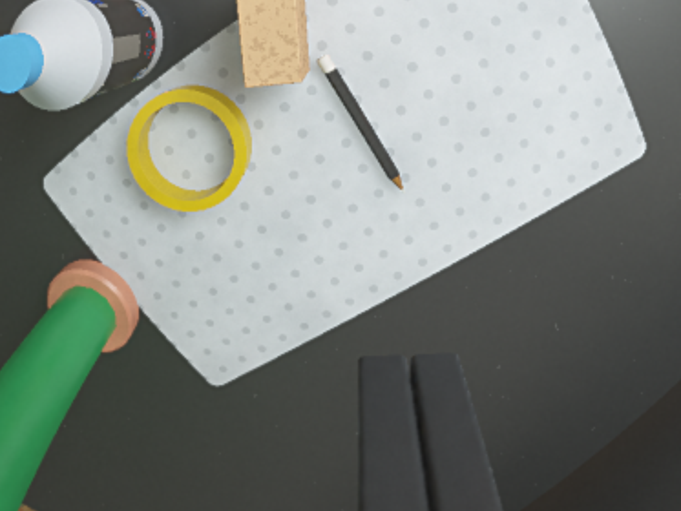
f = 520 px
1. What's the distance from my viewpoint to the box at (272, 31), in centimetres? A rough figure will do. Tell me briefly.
About 28 centimetres from the camera.
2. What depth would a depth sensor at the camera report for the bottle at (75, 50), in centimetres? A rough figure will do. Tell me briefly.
Maybe 24 centimetres.
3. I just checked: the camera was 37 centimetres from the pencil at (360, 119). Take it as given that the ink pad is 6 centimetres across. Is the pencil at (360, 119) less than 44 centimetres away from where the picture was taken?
yes
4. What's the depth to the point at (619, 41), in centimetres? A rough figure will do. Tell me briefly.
34 centimetres.
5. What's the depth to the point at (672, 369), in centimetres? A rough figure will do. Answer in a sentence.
The depth is 49 centimetres.
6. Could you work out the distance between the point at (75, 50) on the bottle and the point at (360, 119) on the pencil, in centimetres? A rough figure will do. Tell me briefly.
20 centimetres
